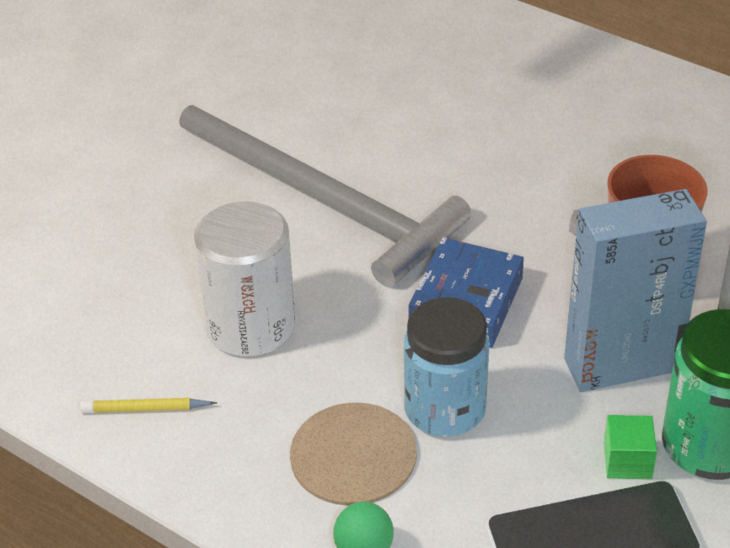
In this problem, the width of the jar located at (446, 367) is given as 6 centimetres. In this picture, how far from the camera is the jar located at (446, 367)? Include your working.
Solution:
Real span ≈ 6.0 cm, as given
Endpoints: (404, 367), (487, 367)
Span in pixels = 487 − 404 = 83 px
Focal length ≈ 1430 px
Distance = focal length × real span / span in pixels = 1430 × 6.0 / 83 = 103.4 cm
